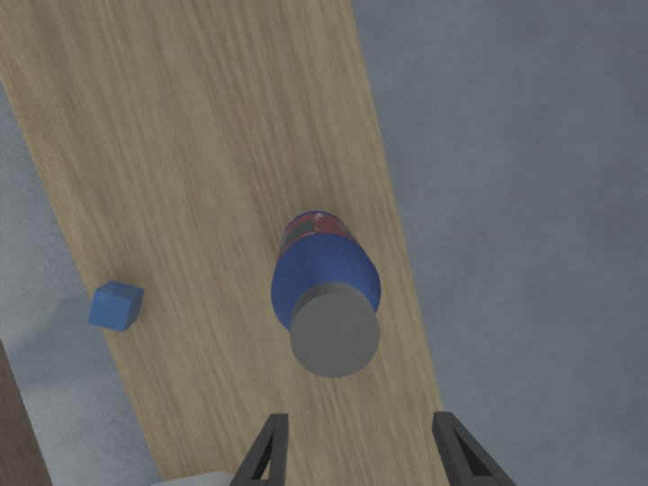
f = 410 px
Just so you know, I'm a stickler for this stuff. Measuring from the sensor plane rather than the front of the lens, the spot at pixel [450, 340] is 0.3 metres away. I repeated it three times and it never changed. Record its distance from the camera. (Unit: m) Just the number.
0.3
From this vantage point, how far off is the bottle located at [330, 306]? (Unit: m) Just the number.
0.132
